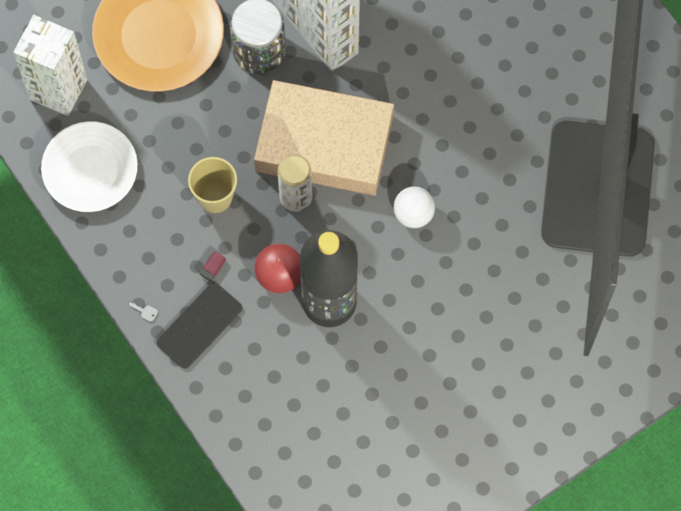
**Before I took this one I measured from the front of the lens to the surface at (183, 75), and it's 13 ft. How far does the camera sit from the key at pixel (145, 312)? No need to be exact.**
Approx. 13 ft.

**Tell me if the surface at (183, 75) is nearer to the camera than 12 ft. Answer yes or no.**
No.

